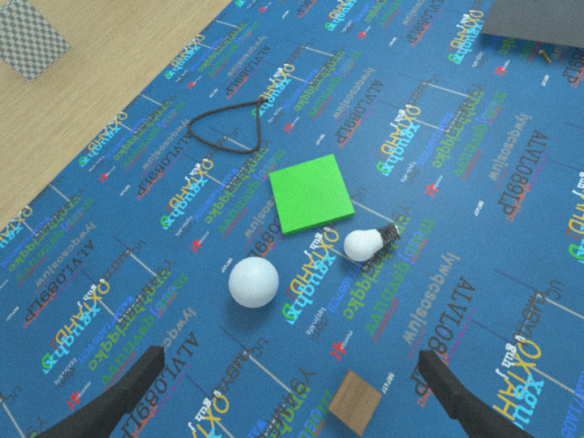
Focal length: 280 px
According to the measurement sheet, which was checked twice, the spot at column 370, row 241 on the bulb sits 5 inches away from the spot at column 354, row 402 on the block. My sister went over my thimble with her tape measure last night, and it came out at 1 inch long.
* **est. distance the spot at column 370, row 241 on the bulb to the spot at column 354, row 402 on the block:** 5 inches.
